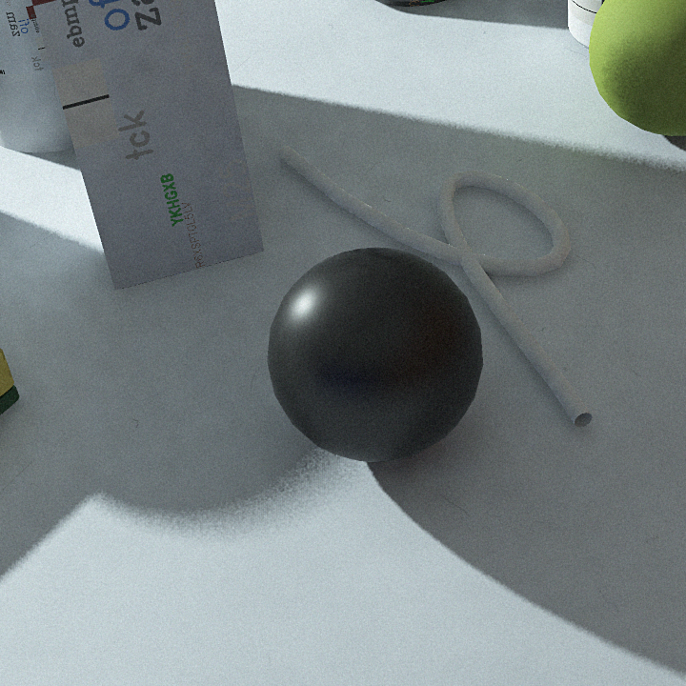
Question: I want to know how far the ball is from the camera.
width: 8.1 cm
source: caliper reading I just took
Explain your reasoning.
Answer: Actual size = 8.1 cm (as stated)
Edges: (268, 354), (482, 354)
Apparent size = 482 - 268 = 214 px
Focal length ≈ 1460 px
Depth = focal length · actual size / apparent size = 1460 · 8.1 / 214 = 55.3 cm
